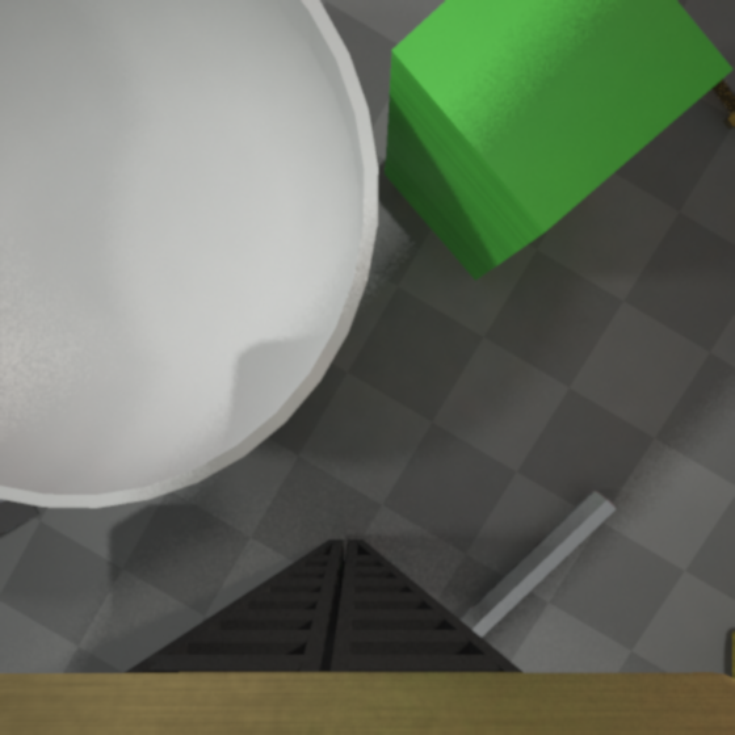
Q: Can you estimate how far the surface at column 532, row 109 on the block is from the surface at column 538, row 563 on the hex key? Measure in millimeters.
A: Approx. 125mm.
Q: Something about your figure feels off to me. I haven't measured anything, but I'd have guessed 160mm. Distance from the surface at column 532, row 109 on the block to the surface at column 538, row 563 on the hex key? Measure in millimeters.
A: Approx. 125mm.
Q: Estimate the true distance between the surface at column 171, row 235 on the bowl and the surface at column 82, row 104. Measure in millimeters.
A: Approx. 46mm.
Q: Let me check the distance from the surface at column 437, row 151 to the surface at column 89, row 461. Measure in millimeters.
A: Approx. 119mm.
